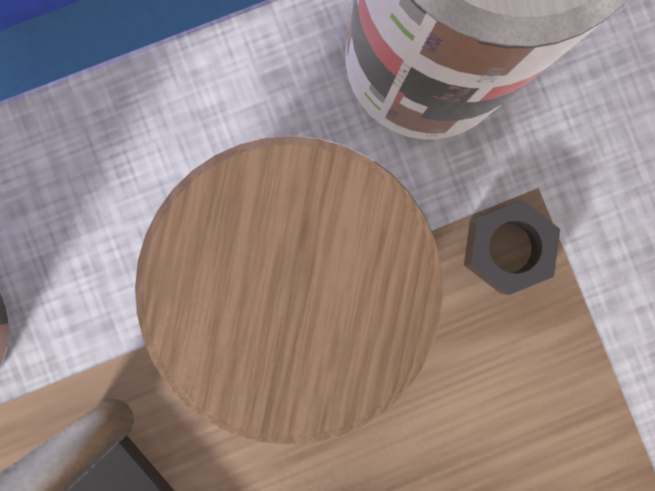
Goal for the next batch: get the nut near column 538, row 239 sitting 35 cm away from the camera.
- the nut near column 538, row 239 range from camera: 28 cm
